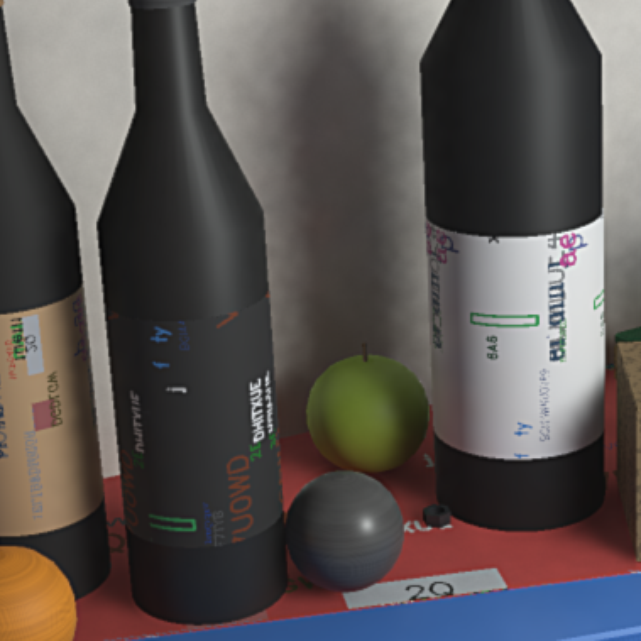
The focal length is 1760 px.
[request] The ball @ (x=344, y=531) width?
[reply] 55 mm.
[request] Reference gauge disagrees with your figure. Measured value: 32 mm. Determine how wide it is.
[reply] 32 mm.
